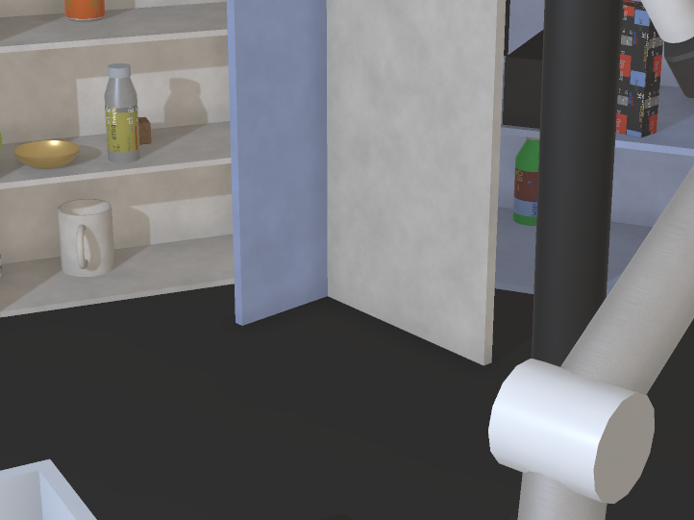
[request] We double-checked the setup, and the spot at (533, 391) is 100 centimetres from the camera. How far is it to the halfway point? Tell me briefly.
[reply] That comes to 50 centimetres.
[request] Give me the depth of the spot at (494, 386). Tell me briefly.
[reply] The distance from the camera to the spot at (494, 386) is 226.3 centimetres.
